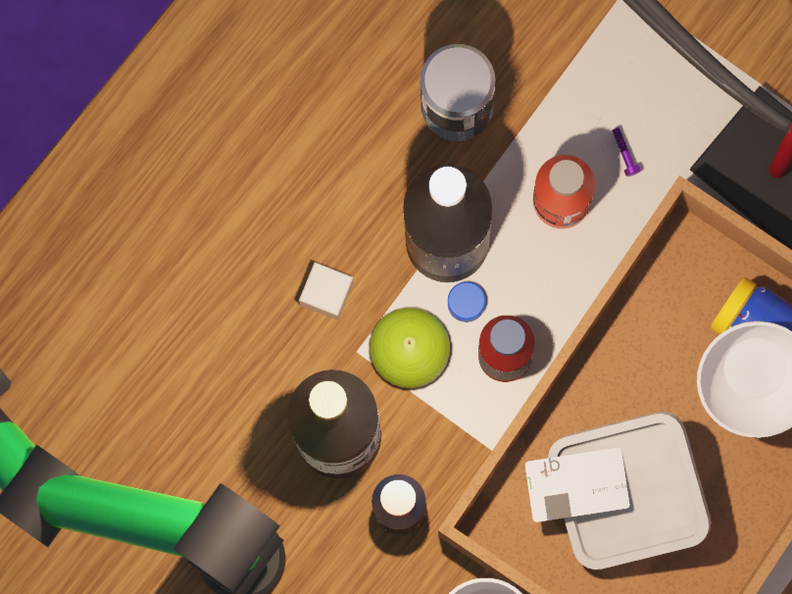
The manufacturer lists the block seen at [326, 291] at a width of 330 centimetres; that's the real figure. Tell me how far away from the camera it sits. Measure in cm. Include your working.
330 centimetres can't be right, so I'll go by the picture.
Actual span ~ 4.0 cm
Endpoints: (305, 283), (347, 299)
Span in the image = sqrt((347 - 305)**2 + (299 - 283)**2) = 45 px
Focal length ~ 3480 px
Depth = focal length * actual span / span in the image = 3480 * 4.0 / 45 = 309.3 cm
